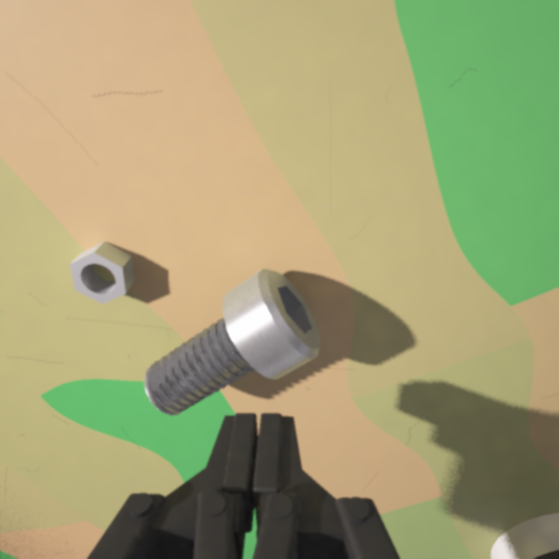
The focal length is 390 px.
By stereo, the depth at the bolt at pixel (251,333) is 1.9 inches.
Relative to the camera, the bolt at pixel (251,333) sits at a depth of 1.9 inches.
